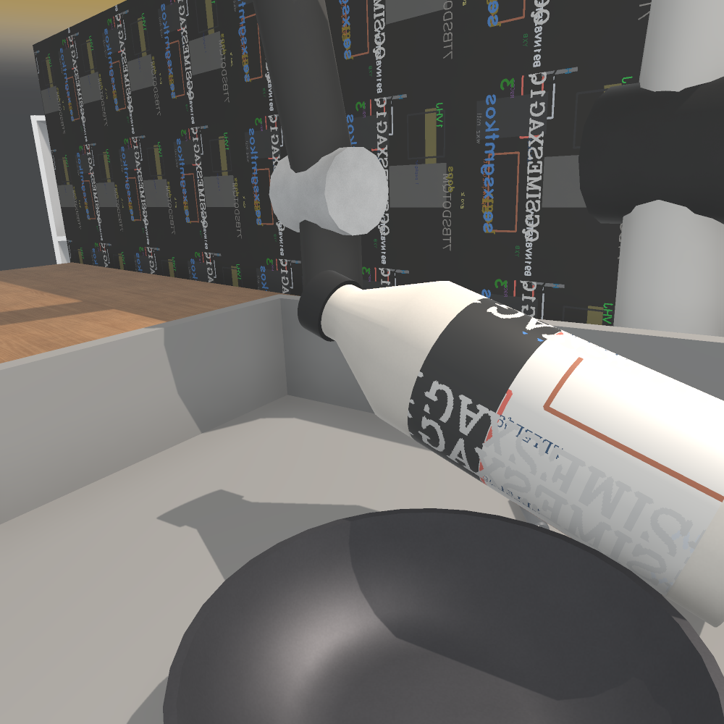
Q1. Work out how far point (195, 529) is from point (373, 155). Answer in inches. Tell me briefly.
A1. Roughly 13.2 in in a straight line.

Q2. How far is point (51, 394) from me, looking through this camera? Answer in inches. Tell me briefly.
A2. I'd say 11.6 in.

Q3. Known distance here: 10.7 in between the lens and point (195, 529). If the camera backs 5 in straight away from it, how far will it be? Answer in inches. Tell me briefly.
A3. That would be 15.7 in.

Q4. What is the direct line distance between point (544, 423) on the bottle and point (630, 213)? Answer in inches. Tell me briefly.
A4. Straight line: 10.4 in.

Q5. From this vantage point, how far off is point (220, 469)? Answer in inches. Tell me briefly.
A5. The camera is 12.9 in from point (220, 469).

